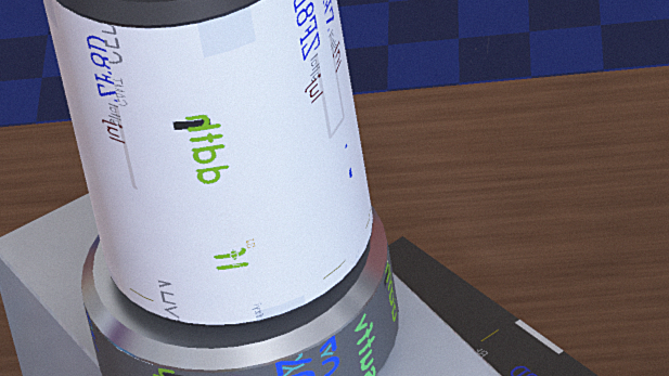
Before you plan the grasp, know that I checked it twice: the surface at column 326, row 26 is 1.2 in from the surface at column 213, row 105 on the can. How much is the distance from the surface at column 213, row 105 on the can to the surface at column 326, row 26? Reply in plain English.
Straight-line distance, the surface at column 213, row 105 on the can to the surface at column 326, row 26: 1.2 in.

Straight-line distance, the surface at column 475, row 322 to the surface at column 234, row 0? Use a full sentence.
Taking depth into account, the surface at column 475, row 322 and the surface at column 234, row 0 are 7.5 in apart.

